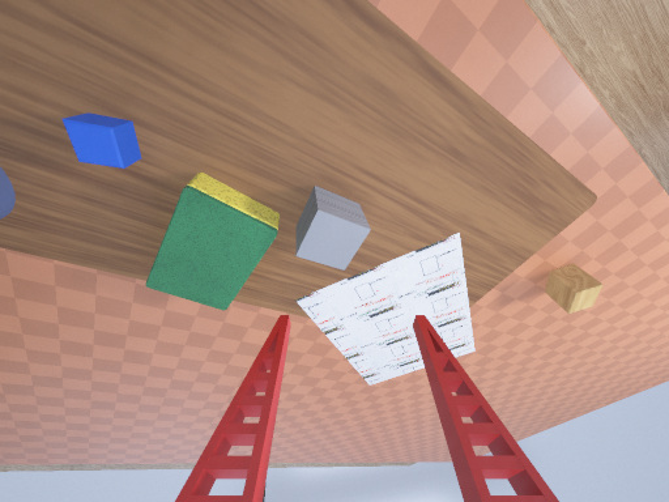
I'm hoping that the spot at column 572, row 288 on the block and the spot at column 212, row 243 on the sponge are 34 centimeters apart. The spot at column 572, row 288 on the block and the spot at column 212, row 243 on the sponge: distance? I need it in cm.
about 42 centimeters
